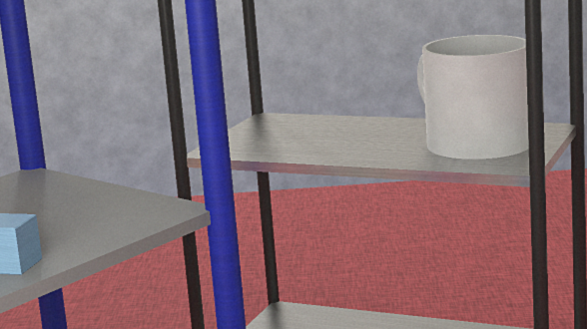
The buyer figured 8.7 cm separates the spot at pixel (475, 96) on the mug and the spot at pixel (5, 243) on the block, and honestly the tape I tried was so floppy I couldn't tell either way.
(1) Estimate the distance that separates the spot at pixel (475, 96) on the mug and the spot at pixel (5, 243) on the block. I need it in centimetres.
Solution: 43.6 cm
